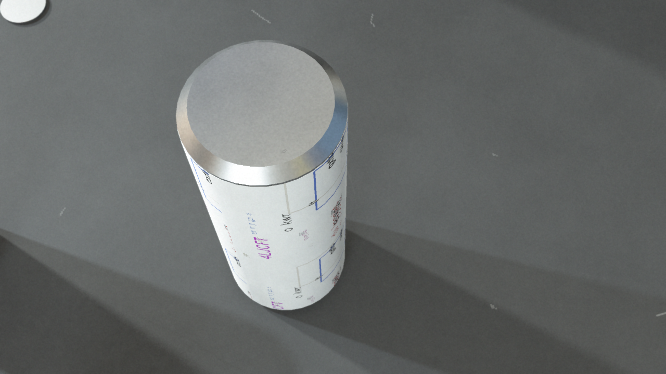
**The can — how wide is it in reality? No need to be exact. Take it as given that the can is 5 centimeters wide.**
5 centimeters

